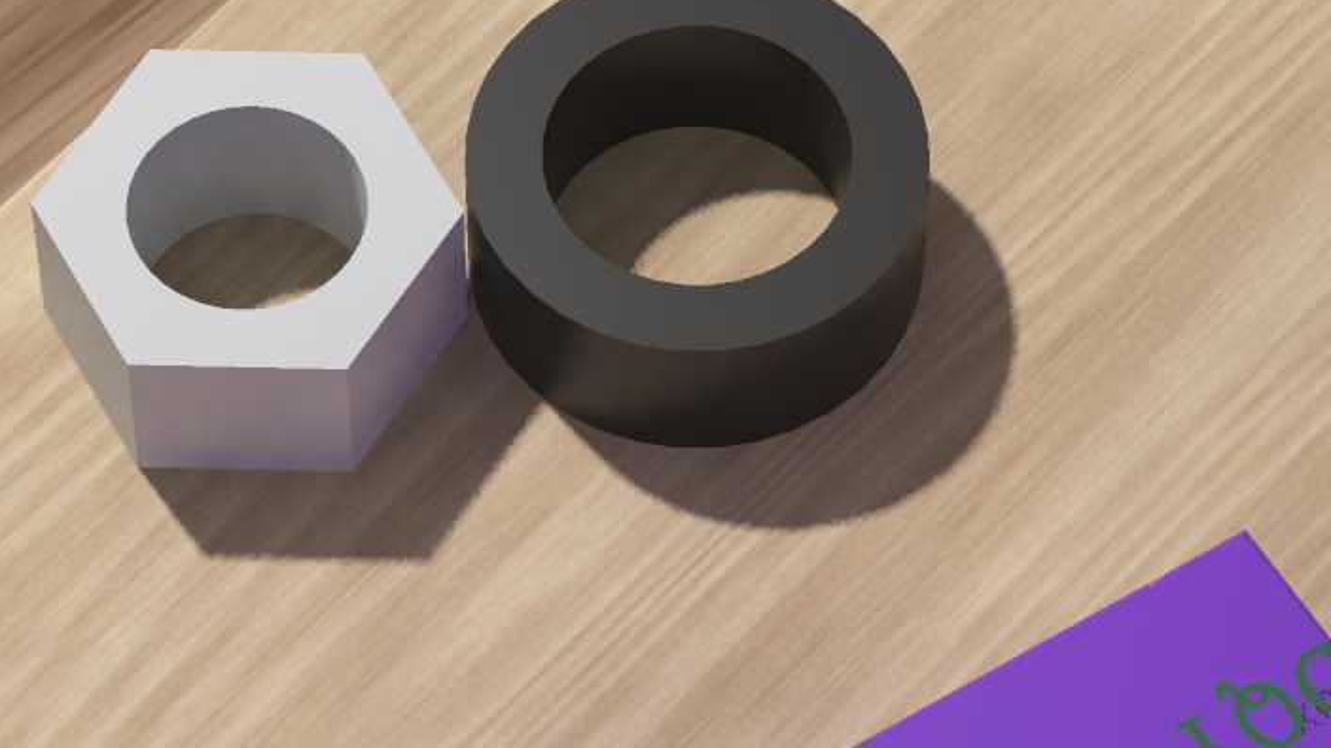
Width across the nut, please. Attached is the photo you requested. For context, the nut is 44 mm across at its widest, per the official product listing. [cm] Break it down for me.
True size ≈ 4.4 cm (given)
No estimate is needed, so the answer is 4.4 cm.
